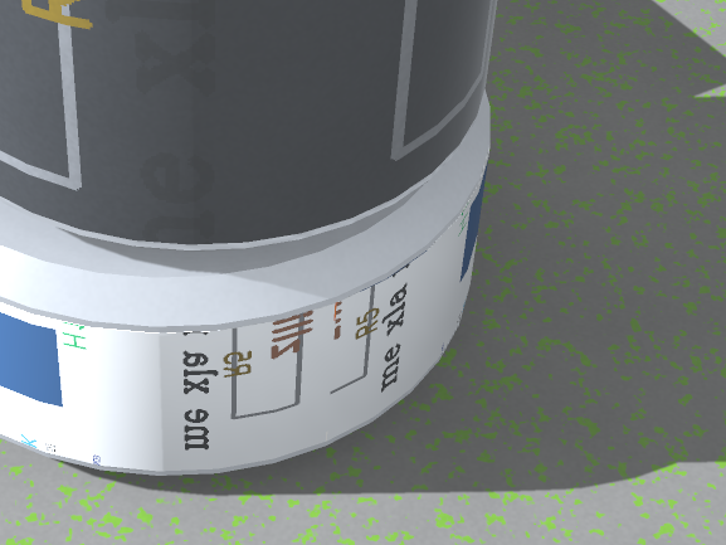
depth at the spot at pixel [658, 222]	26 cm
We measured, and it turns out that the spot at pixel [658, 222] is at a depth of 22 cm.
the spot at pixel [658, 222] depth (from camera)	22 cm
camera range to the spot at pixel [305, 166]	16 cm
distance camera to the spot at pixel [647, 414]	20 cm
